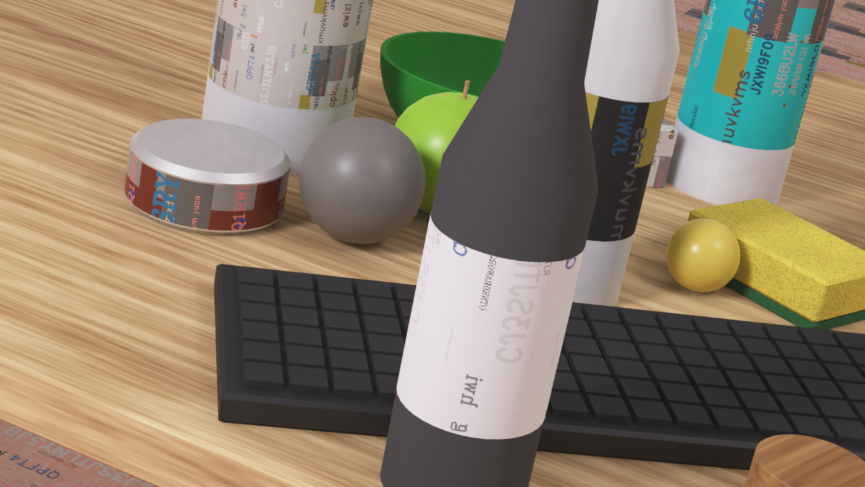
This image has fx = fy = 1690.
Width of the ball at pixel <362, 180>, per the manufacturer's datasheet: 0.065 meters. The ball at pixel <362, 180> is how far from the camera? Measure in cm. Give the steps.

Physical span ≈ 6.5 cm (as stated)
Edge pixels: (302, 200), (421, 160)
Span in the image = √((421 − 302)² + (200 − 160)²) = 126 px
Distance = focal length × physical span / span in the image = 1690 × 6.5 / 126 = 87.2 cm
